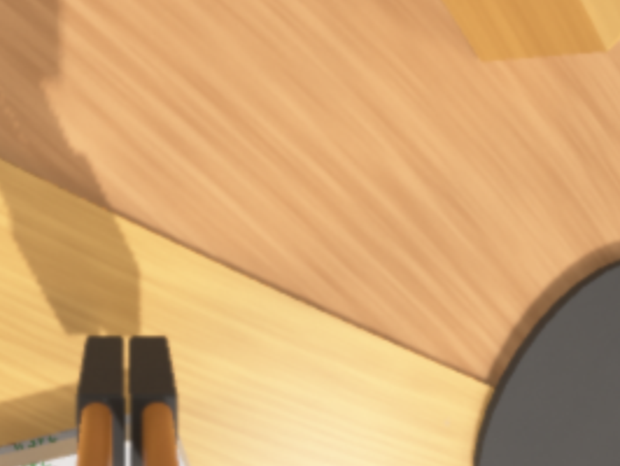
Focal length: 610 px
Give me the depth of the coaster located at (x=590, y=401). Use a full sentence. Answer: The camera is separated from the coaster located at (x=590, y=401) by 176 millimeters.
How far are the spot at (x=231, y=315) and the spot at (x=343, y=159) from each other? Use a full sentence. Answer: Taking depth into account, the spot at (x=231, y=315) and the spot at (x=343, y=159) are 45 millimeters apart.
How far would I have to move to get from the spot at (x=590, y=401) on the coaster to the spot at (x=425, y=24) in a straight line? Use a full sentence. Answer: Measured in 3D, the distance from the spot at (x=590, y=401) on the coaster to the spot at (x=425, y=24) is 124 millimeters.
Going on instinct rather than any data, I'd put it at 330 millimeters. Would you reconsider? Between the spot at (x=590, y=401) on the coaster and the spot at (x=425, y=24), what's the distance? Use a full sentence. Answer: Going straight from the spot at (x=590, y=401) on the coaster to the spot at (x=425, y=24) covers 124 millimeters.
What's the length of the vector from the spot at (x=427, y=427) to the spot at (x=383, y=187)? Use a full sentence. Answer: From the spot at (x=427, y=427) to the spot at (x=383, y=187) it is 69 millimeters.
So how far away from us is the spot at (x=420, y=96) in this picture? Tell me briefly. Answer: The spot at (x=420, y=96) sits 145 millimeters from the camera.
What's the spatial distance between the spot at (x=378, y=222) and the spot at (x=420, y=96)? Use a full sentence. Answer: Measured point to point, the spot at (x=378, y=222) and the spot at (x=420, y=96) are 32 millimeters apart.
